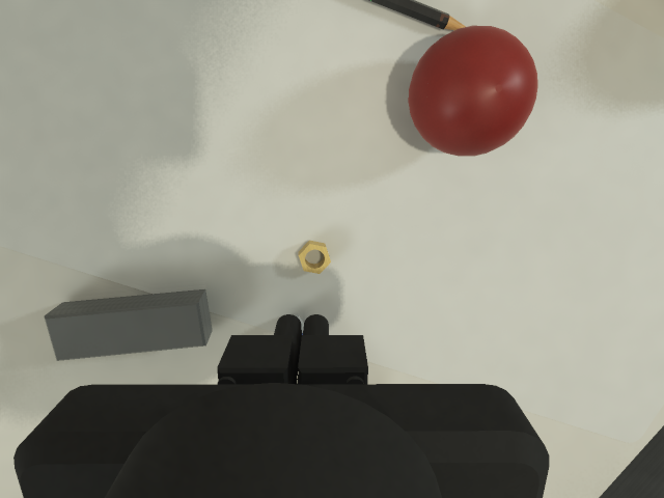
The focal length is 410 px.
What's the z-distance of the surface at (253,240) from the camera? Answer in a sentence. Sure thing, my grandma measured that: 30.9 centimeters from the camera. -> Measured from the camera, the surface at (253,240) is 30.9 centimeters away.
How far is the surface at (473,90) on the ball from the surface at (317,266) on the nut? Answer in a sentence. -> The straight-line distance between the surface at (473,90) on the ball and the surface at (317,266) on the nut is 15.9 centimeters.
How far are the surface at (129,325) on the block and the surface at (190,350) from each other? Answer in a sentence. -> The 3D distance between the surface at (129,325) on the block and the surface at (190,350) comes to 5.6 centimeters.
